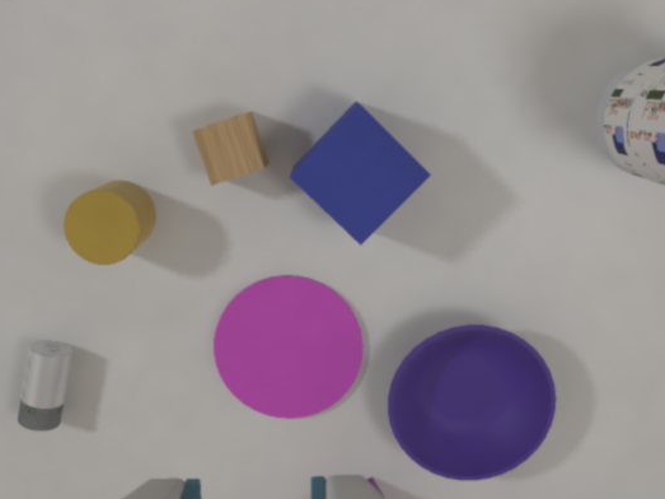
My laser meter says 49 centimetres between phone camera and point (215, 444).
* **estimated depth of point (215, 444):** 49 centimetres.
